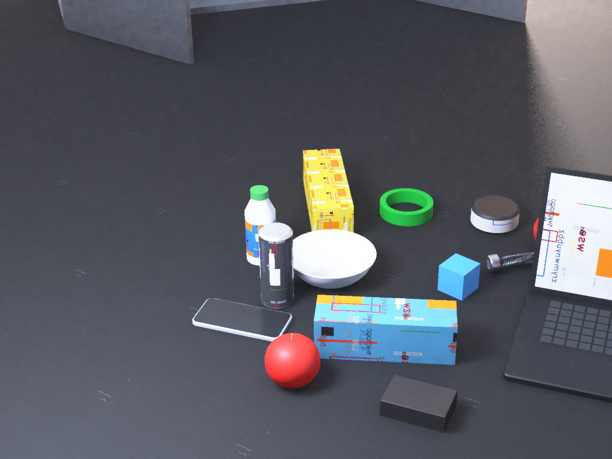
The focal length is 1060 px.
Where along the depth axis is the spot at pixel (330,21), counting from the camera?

approx. 9.2 ft

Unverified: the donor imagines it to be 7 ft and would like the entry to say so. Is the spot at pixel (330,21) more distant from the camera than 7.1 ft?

yes

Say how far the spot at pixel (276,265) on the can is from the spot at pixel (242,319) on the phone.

approx. 0.3 ft

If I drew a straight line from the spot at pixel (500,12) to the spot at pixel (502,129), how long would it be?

approx. 2.2 ft

